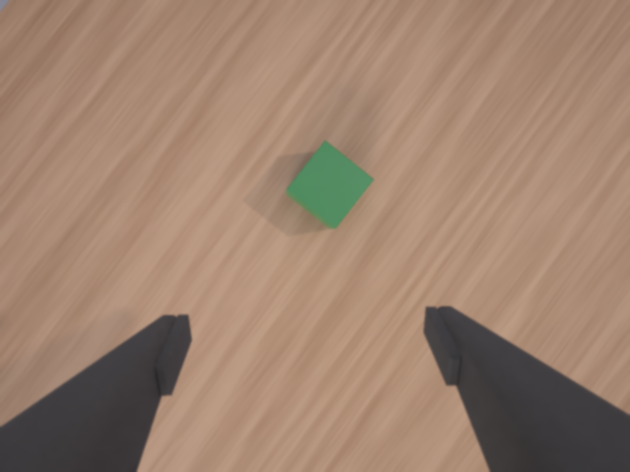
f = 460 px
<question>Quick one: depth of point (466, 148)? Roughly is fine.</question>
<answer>~23 centimeters</answer>
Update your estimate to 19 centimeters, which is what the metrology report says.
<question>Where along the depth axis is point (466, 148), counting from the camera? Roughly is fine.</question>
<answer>19 centimeters</answer>
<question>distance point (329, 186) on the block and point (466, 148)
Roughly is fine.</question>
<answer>~7 centimeters</answer>
